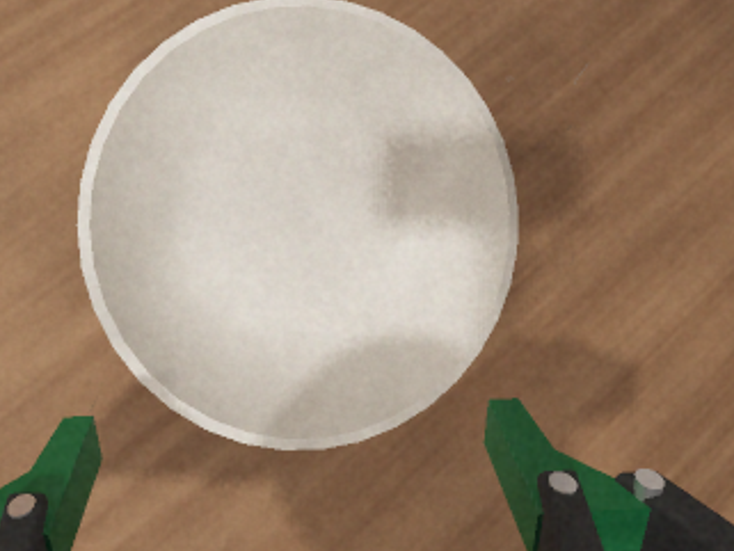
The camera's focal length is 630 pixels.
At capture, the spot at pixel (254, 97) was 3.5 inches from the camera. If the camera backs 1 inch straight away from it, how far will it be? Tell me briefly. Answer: It works out to 4.5 inches.
